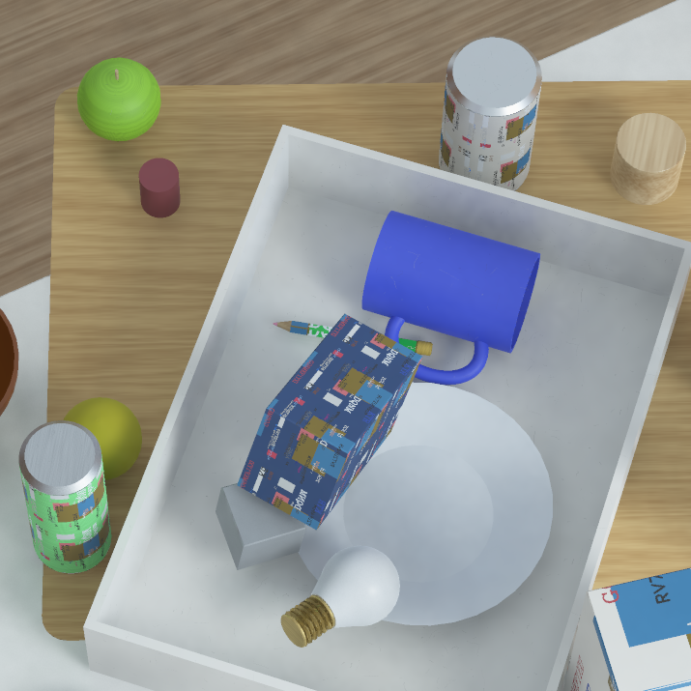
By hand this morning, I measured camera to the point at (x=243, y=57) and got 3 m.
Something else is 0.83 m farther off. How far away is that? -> 3.83 m
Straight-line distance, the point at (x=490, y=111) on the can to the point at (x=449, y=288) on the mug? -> approximately 0.13 m
